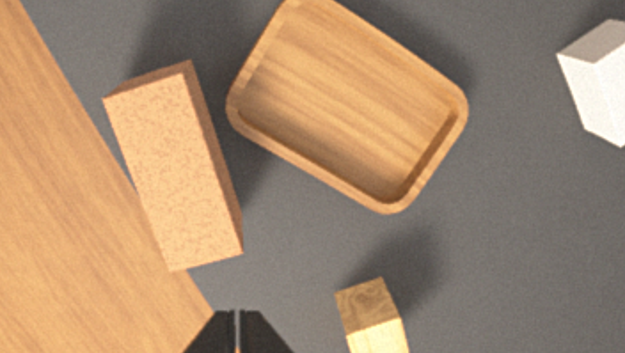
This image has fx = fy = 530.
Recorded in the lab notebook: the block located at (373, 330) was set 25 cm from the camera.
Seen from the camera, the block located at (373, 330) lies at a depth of 25 cm.
